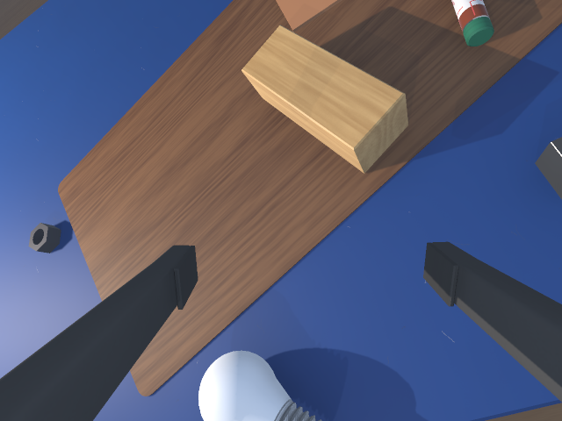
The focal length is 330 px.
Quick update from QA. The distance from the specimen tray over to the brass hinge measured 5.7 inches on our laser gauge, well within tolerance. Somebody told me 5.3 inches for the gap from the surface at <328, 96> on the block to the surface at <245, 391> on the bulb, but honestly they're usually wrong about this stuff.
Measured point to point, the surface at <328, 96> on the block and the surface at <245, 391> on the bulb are 7.1 inches apart.
